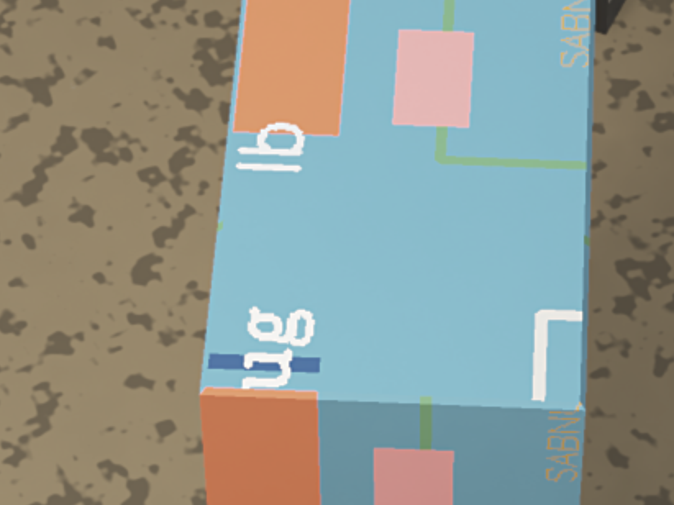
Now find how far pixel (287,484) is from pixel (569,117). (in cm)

roughly 6.8 centimeters

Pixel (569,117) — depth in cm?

roughly 54.1 centimeters

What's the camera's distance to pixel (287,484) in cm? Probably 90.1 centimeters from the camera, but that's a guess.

roughly 52.5 centimeters

